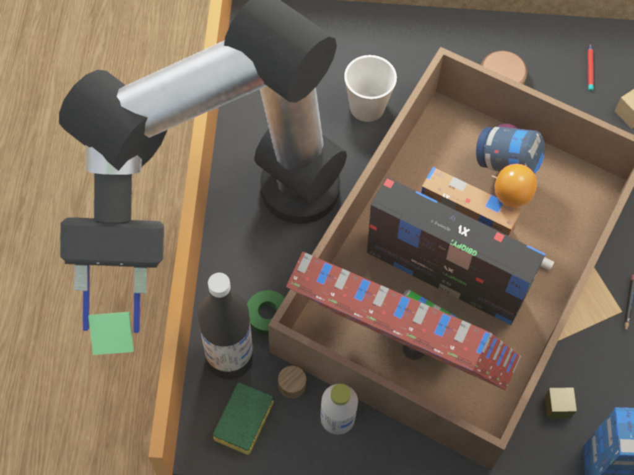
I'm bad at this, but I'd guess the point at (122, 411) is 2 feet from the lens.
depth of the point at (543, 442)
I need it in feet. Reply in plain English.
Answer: The range from the camera to the point at (543, 442) is 6 feet.
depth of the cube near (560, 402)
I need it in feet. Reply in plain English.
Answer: In camera coordinates, the cube near (560, 402) has a depth of 6 feet.
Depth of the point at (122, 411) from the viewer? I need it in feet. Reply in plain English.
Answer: The z-distance from the camera to the point at (122, 411) is 9 feet.
